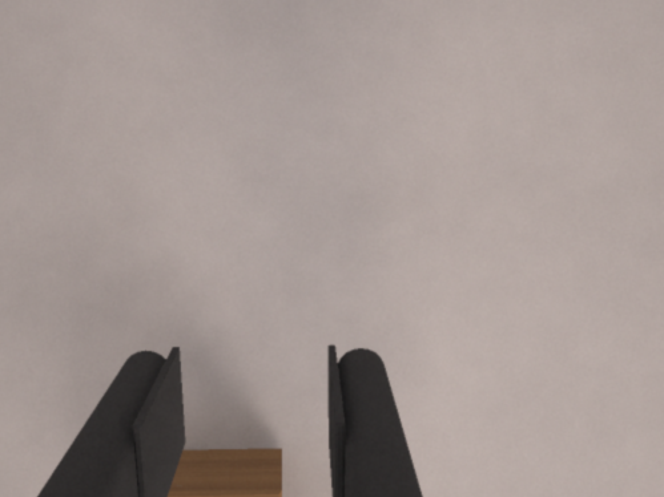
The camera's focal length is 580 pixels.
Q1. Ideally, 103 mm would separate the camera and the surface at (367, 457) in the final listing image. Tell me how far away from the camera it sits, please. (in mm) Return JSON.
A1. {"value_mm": 78}

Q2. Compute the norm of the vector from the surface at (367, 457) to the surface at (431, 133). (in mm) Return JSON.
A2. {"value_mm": 206}

